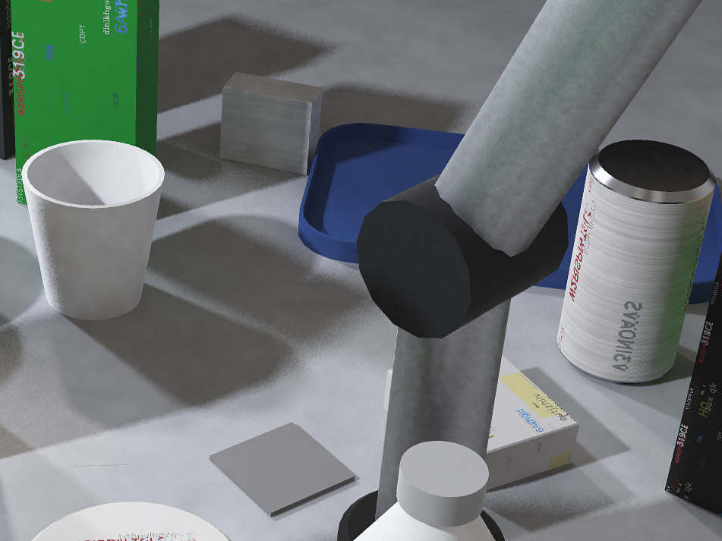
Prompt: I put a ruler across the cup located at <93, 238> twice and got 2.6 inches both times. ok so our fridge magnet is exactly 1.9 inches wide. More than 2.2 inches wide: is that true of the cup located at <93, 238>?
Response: Yep.

